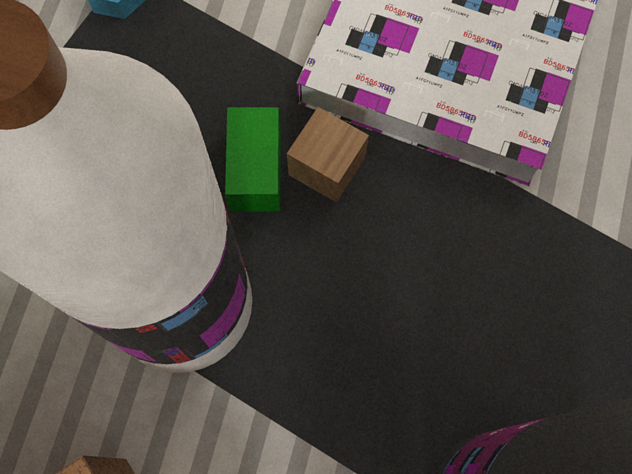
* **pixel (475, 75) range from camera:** 512 millimeters.
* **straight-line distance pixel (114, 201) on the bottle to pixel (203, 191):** 42 millimeters.
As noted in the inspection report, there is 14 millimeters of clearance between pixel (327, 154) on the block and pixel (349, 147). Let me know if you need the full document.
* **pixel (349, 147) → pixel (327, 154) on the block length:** 14 millimeters.
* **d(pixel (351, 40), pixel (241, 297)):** 187 millimeters.
